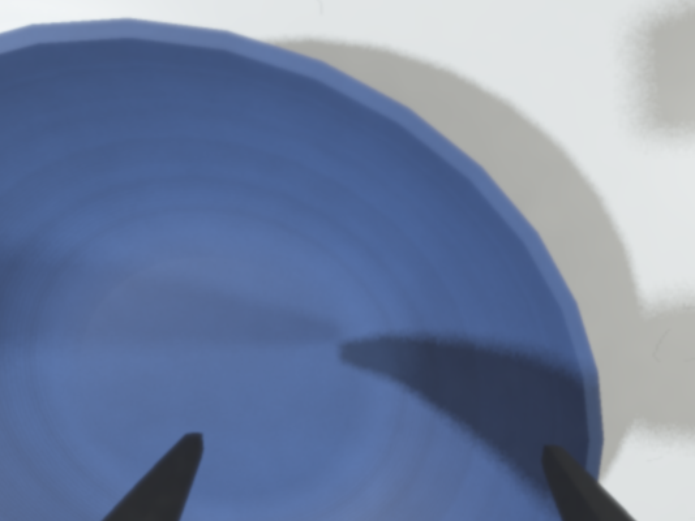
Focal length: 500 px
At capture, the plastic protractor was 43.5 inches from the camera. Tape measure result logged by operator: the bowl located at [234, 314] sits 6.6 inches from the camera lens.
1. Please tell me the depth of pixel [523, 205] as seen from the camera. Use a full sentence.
The scene depth at pixel [523, 205] is 6.2 inches.
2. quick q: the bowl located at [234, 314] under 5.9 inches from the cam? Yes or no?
No
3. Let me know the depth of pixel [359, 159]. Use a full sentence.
The scene depth at pixel [359, 159] is 4.9 inches.
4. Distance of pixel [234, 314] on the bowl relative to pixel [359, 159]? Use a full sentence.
From pixel [234, 314] on the bowl to pixel [359, 159] it is 2.9 inches.
